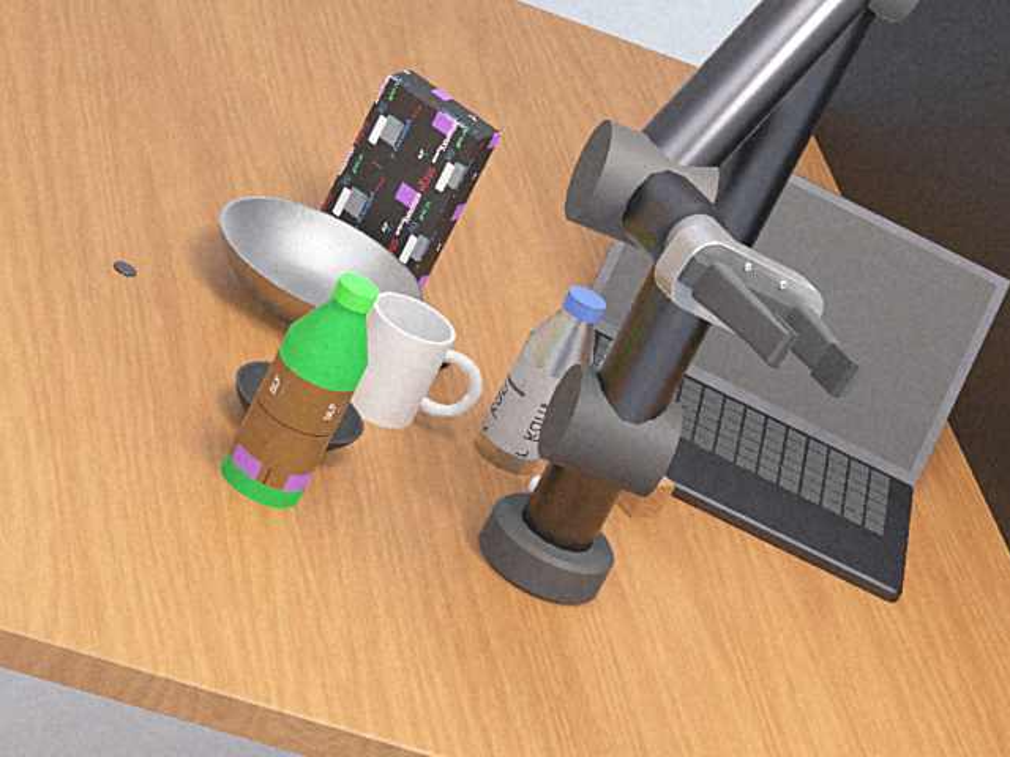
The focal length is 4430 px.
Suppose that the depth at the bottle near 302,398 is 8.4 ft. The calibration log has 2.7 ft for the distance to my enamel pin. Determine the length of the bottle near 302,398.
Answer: 0.5 ft
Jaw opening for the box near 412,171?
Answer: 0.3 ft
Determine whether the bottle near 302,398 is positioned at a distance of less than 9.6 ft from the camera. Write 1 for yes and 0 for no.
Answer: 1
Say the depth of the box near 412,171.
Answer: 9.5 ft
